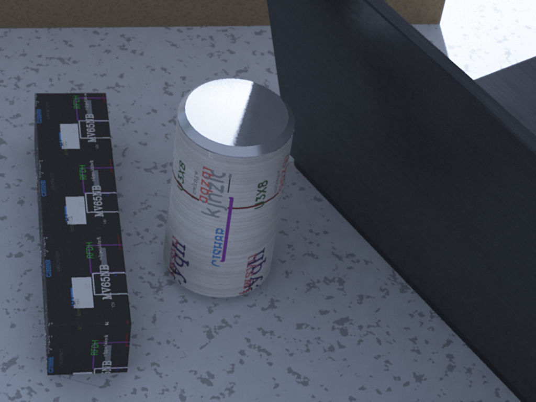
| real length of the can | 13.3 cm |
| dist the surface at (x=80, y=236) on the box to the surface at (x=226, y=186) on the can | 9.5 cm |
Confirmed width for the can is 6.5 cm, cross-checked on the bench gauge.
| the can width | 6.5 cm |
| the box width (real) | 4.7 cm |
